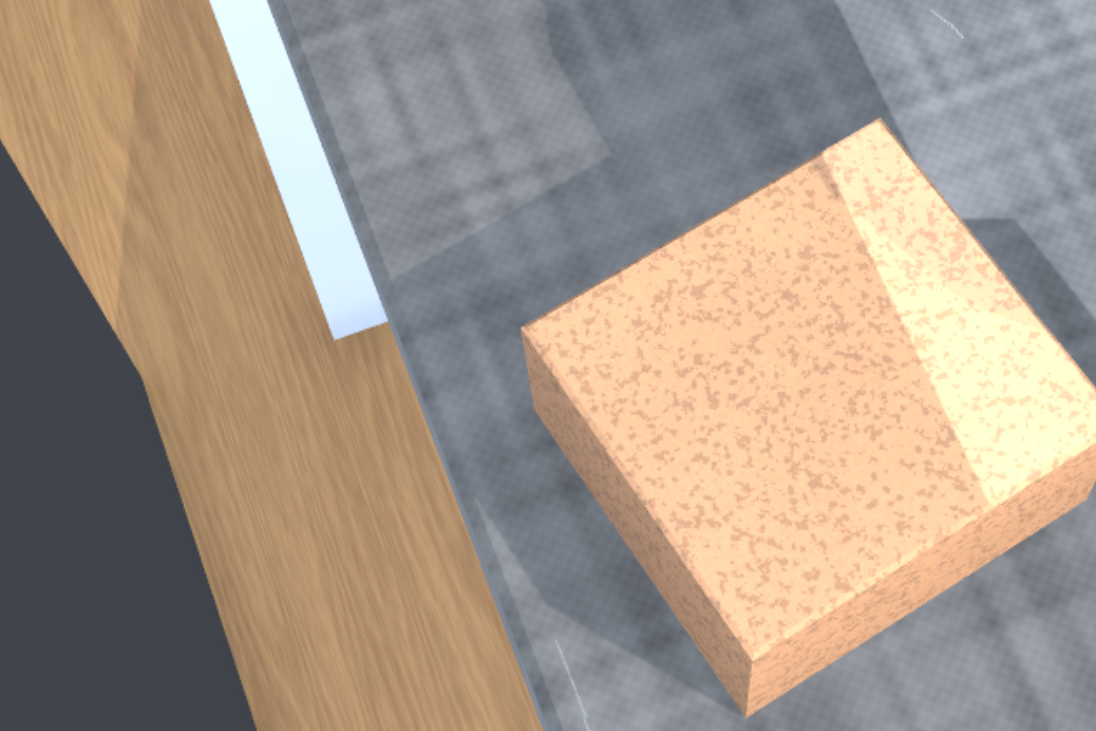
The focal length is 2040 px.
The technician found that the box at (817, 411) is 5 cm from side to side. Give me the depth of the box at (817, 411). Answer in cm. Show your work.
Physical span ~ 5.0 cm (from the question)
Edges: (618, 532), (1009, 282)
Span in the image = sqrt((1009 - 618)**2 + (532 - 282)**2) = 464 px
Distance = focal length * physical span / span in the image = 2040 * 5.0 / 464 = 22.0 cm
